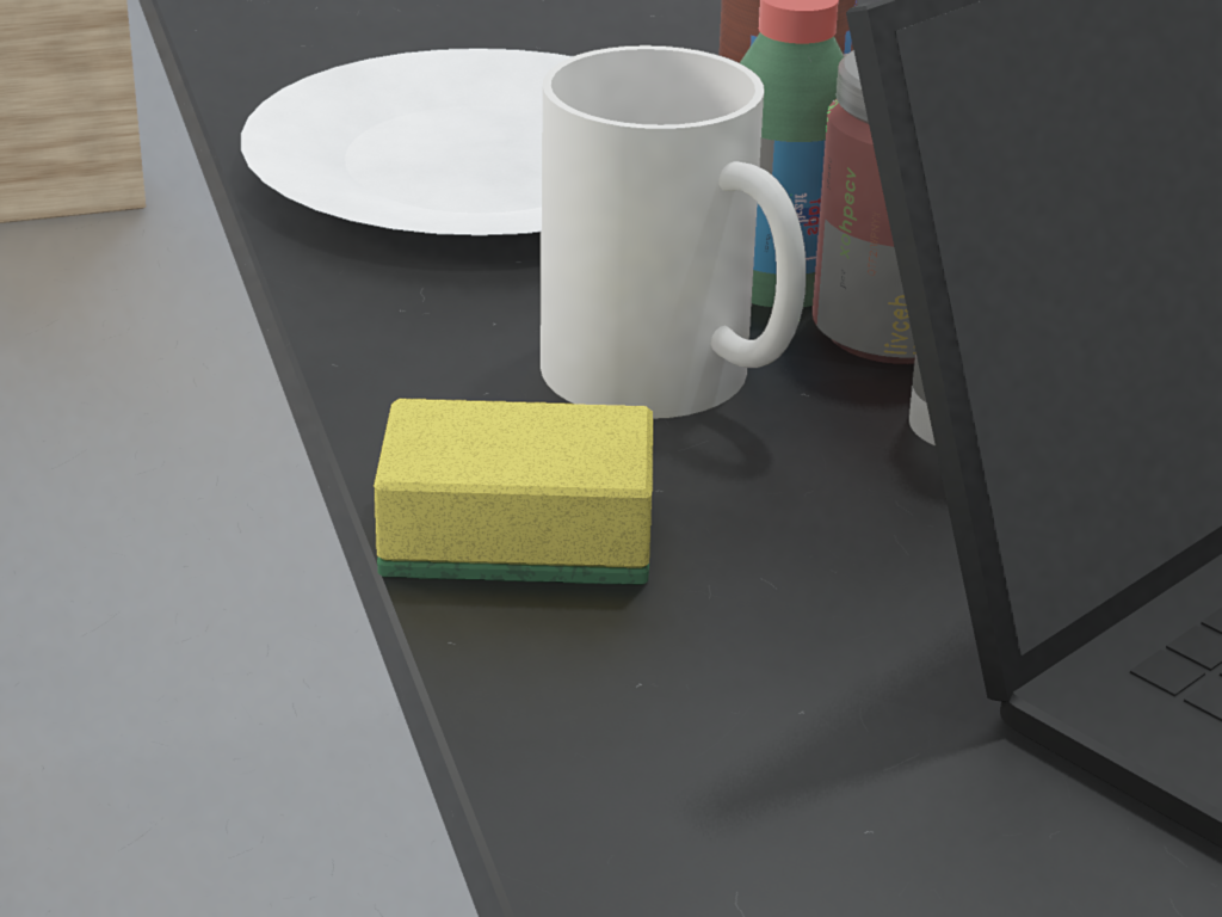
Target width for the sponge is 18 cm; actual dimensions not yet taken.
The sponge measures 8.8 cm across.
